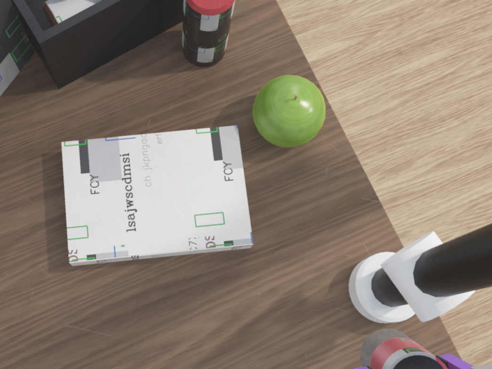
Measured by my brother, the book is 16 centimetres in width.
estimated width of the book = 16 centimetres
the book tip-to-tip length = 22.8 centimetres
